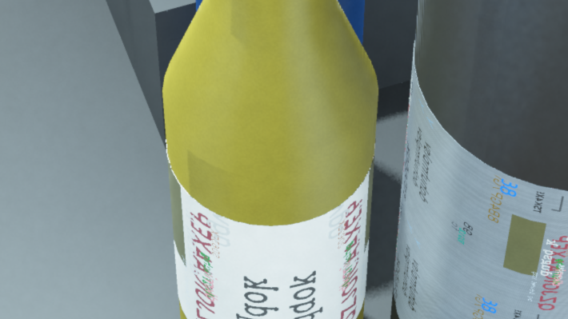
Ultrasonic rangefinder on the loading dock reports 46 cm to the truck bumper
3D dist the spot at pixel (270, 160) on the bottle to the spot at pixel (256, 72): 3 cm
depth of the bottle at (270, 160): 52 cm
